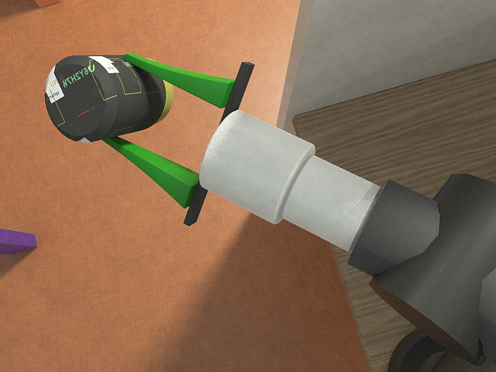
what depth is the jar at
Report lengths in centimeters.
41.2 centimetres

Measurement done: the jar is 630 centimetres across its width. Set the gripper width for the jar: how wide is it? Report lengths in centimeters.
About 6.2 centimetres, going by the photo. Is 630 centimetres a typo?

